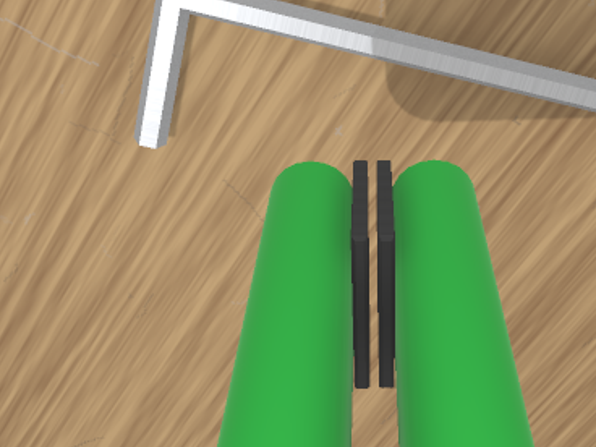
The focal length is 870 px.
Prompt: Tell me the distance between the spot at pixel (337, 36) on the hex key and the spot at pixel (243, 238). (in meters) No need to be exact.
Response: 0.04 meters

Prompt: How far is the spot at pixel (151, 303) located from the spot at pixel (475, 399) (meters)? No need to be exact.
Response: 0.11 meters

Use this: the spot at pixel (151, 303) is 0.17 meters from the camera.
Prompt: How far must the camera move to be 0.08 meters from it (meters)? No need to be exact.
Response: 0.09 meters

